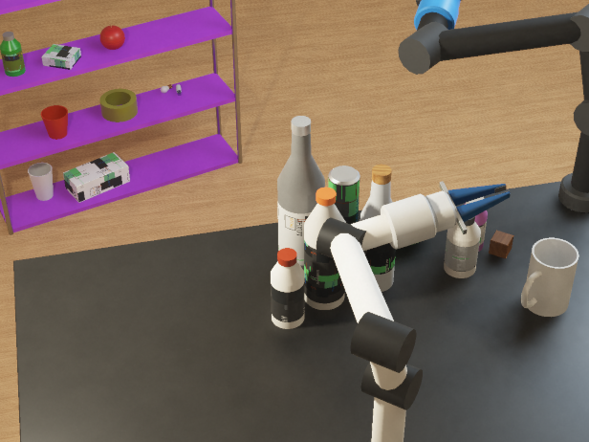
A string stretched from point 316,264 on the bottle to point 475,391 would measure 1 foot.
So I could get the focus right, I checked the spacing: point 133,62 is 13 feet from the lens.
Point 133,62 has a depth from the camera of 13 feet.
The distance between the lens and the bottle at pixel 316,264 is 6 feet.
